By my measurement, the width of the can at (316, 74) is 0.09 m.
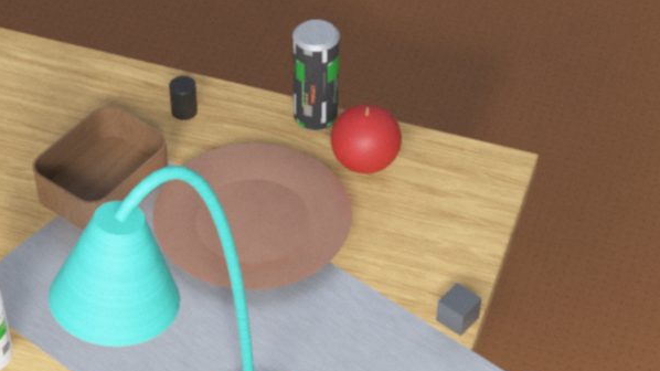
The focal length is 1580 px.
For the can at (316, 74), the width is 0.09 m.
